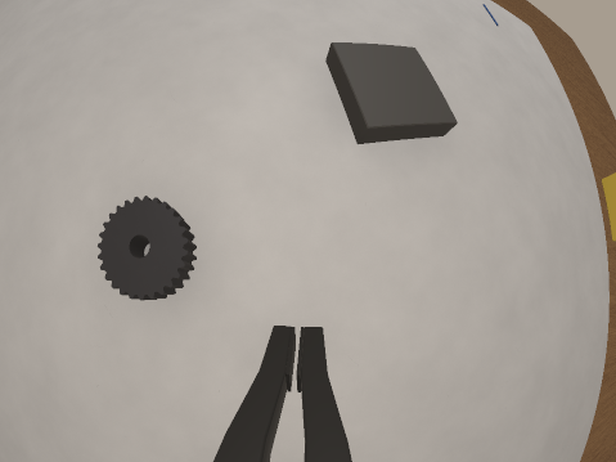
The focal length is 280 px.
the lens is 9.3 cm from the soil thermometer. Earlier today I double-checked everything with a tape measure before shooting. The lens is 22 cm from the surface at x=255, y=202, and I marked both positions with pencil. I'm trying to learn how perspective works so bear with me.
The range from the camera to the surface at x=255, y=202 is 22 cm.
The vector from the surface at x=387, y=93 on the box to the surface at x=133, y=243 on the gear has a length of 25.4 cm.
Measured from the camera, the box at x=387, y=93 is 23.2 cm away.
